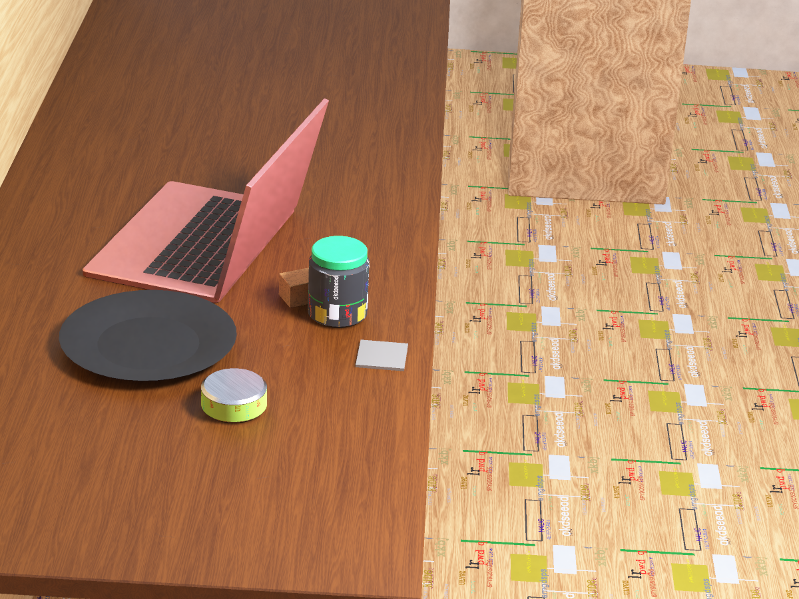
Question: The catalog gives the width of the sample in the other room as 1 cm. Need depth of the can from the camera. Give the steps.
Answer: Real size ≈ 8.3 cm
Edges: (201, 395), (266, 395)
Size in the image = 266 − 201 = 65 px
Focal length ≈ 1920 px
Distance from the camera = focal length × real size ÷ size in the image = 1920 × 8.3 ÷ 65 = 245.2 cm
